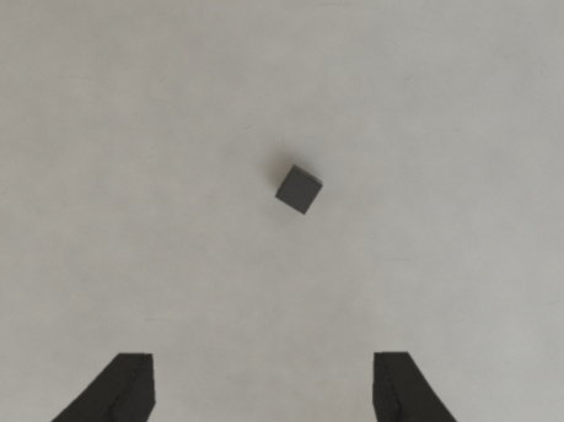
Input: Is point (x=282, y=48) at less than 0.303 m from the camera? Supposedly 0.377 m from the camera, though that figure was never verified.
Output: no
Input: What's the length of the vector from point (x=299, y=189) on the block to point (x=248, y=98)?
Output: ~0.074 m
